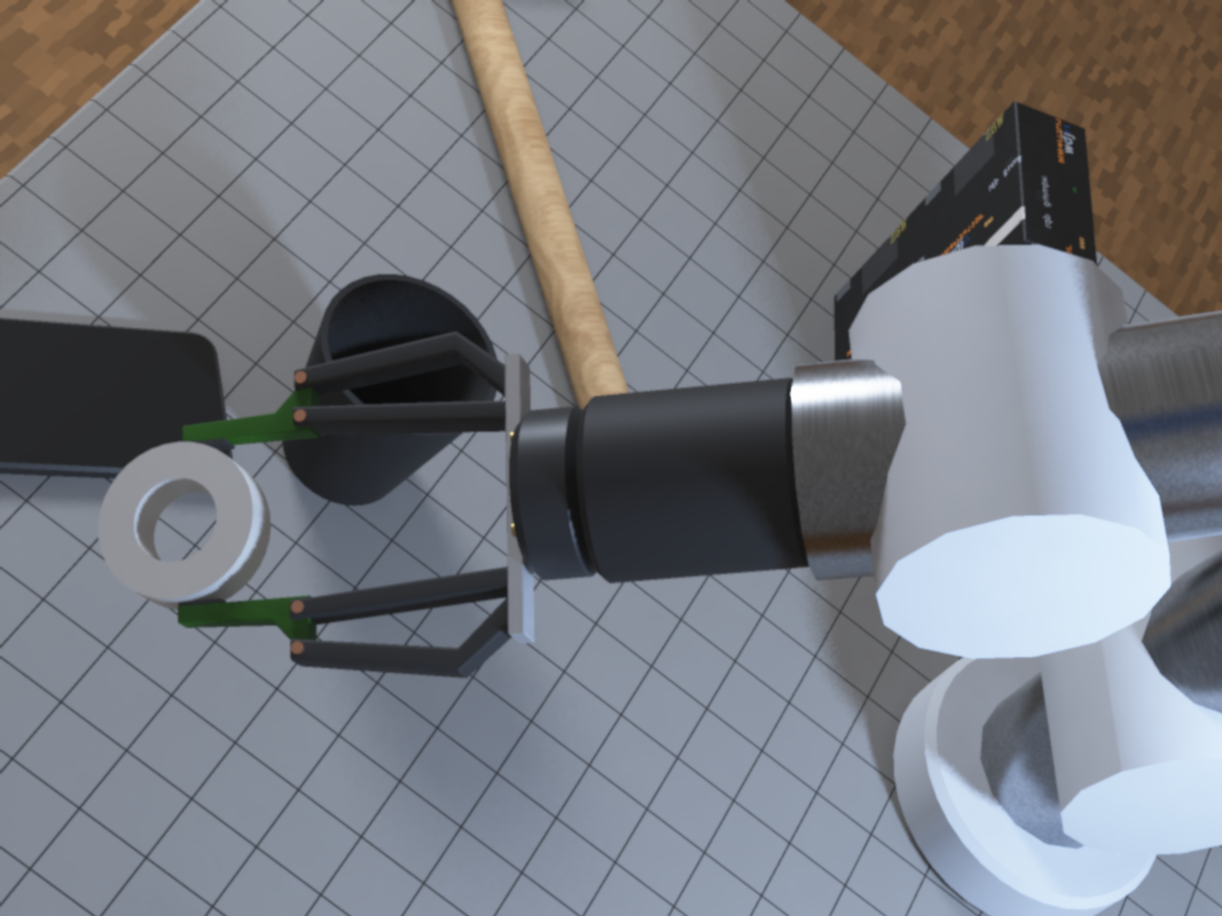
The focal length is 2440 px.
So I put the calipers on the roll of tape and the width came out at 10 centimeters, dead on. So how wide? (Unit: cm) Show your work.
Actual size ≈ 10.0 cm (as stated)
Answer: 10.0 cm
